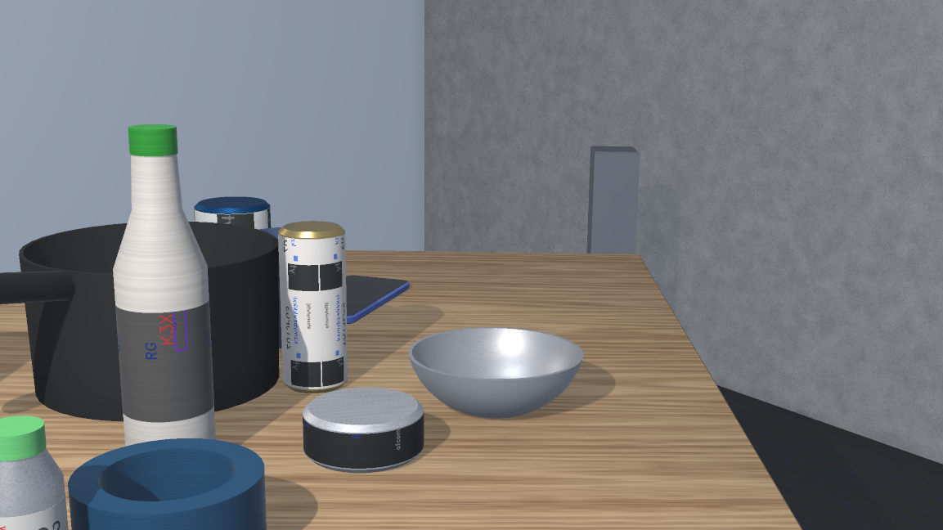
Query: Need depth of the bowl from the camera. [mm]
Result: 976
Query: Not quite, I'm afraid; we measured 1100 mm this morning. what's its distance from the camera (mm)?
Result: 1100
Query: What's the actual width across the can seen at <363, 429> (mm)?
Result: 93
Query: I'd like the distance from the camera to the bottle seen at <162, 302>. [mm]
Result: 843
